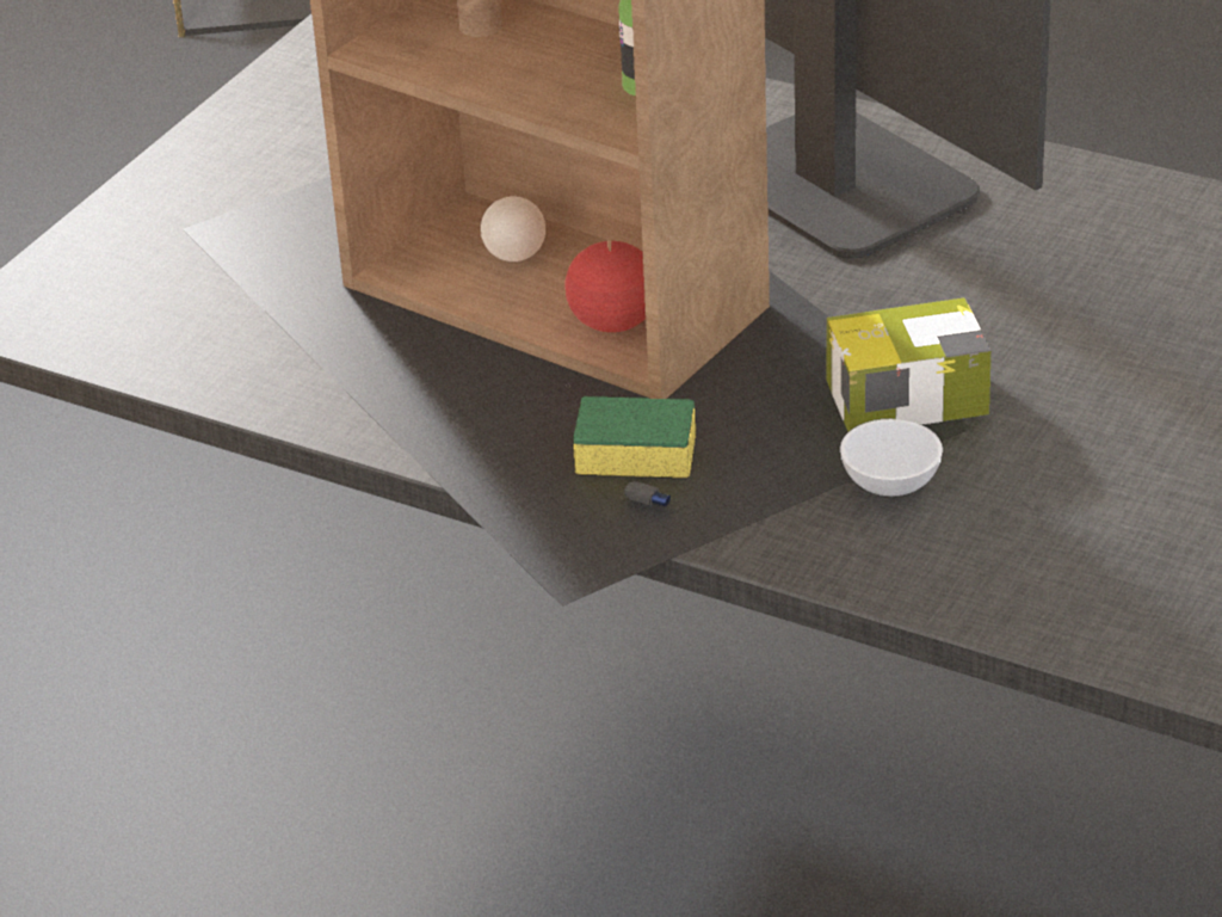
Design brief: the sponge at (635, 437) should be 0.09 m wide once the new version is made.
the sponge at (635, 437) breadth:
0.07 m
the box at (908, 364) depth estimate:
2.49 m
